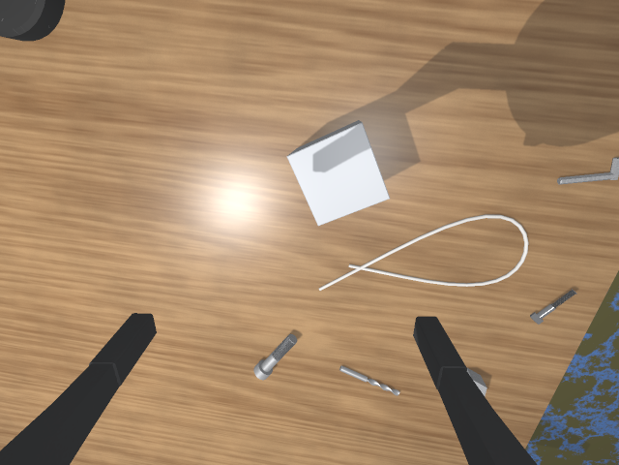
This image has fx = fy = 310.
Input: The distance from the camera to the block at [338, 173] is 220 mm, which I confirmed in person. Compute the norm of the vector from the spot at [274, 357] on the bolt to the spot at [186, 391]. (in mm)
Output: It comes to 141 mm.
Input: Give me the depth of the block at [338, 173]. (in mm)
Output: The depth is 220 mm.
